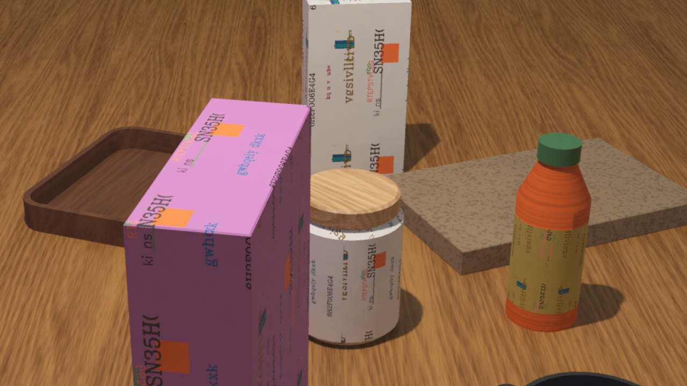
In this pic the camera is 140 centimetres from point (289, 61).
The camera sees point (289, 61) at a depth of 140 centimetres.
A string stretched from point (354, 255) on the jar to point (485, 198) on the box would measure 24.9 centimetres.
